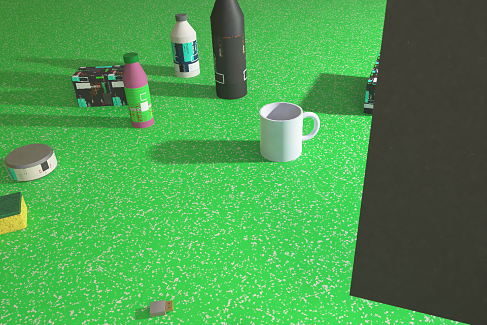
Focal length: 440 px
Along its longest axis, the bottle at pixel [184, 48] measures 16.1 centimetres.
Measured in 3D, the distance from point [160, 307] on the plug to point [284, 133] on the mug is 37.8 centimetres.
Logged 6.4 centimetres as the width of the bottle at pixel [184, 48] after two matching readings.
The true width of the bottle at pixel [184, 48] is 6.4 centimetres.
